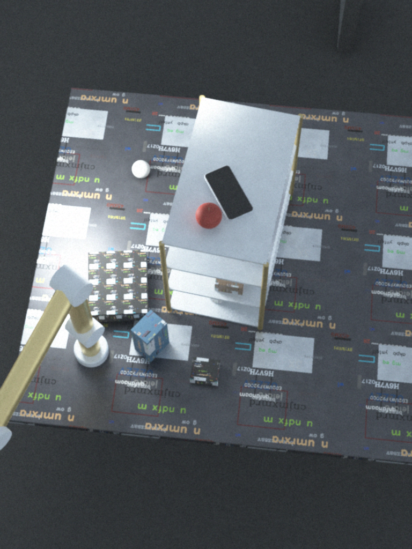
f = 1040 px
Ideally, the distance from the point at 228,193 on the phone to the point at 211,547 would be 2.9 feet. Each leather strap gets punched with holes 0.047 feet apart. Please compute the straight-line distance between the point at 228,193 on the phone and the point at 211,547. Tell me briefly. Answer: About 4.6 feet.
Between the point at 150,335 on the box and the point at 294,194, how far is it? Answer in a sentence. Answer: My estimate is 2.3 feet.
